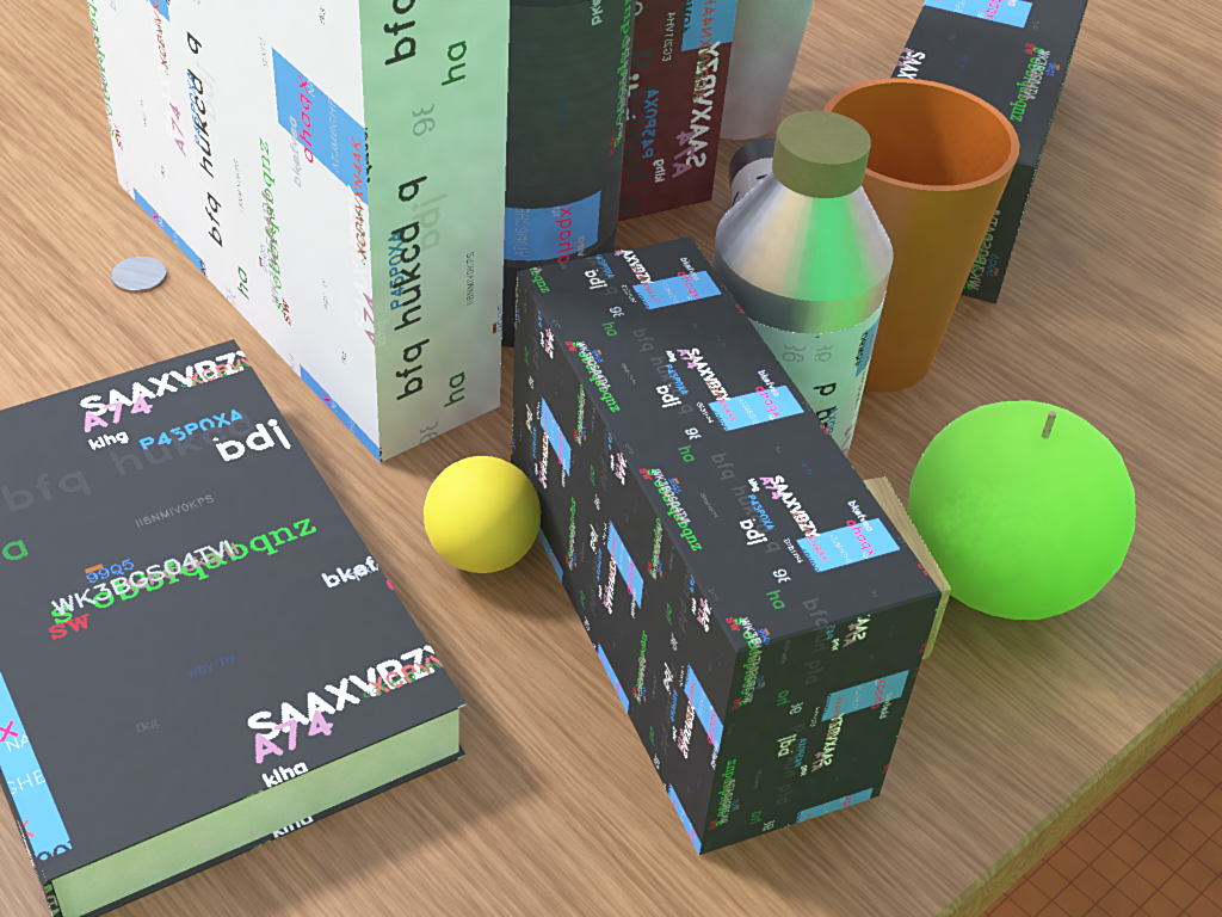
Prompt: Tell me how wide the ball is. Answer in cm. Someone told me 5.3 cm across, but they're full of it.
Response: 3.9

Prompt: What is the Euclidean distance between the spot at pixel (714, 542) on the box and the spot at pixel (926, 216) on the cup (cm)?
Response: 18.5

